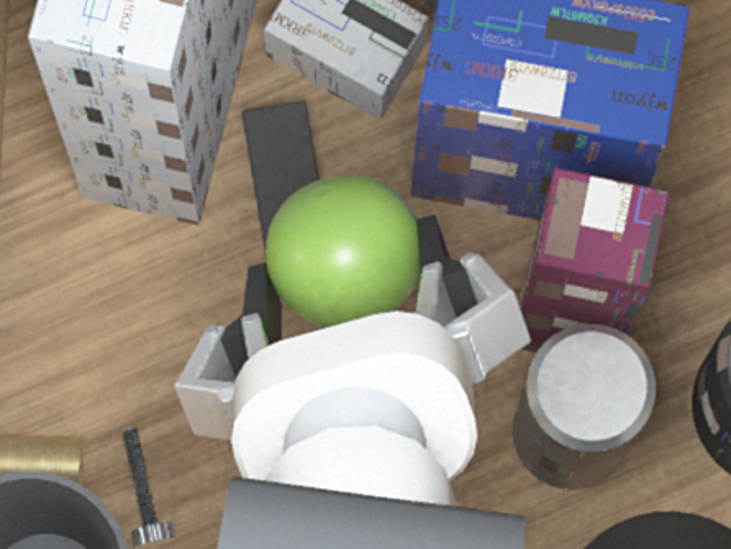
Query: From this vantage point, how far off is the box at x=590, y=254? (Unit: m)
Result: Looks like 1.4 m.
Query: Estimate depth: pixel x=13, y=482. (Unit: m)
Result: 1.5 m or so.
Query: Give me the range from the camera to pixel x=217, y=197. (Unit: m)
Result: Pixel x=217, y=197 sits about 1.6 m away.
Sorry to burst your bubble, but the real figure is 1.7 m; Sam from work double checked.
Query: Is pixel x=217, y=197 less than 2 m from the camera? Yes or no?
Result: yes
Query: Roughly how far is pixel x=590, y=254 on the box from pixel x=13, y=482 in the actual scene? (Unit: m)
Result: Straight line: 0.3 m.
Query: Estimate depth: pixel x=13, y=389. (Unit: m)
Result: That's 1.7 m.
